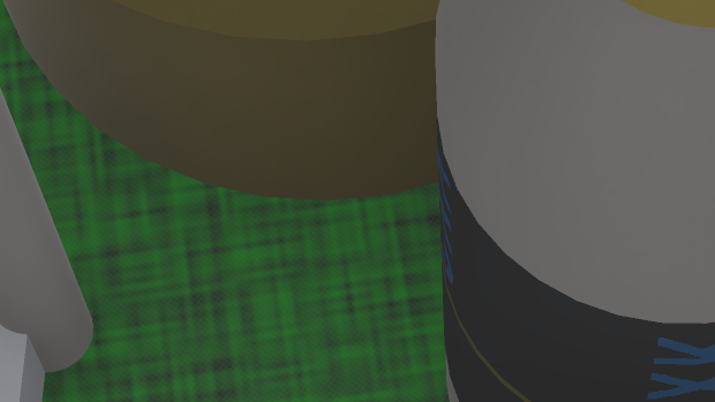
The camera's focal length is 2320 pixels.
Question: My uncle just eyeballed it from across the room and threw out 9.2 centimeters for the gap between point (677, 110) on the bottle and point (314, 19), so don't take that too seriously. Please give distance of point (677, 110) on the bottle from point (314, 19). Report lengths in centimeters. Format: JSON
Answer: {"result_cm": 8.9}

